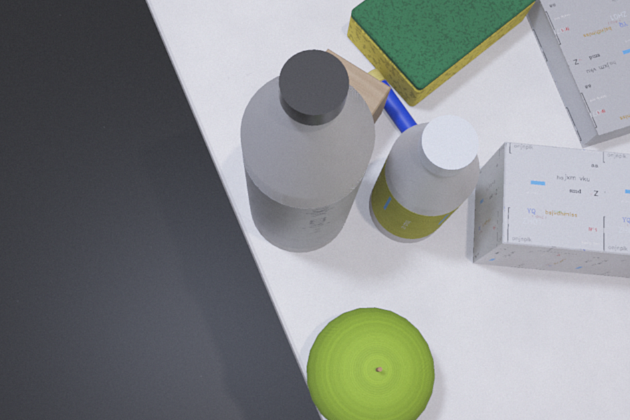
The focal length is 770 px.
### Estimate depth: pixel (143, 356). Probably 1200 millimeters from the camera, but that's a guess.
Approx. 1332 millimeters.

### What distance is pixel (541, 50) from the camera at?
Approx. 567 millimeters.

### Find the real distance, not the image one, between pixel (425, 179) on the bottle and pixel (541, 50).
Approx. 209 millimeters.

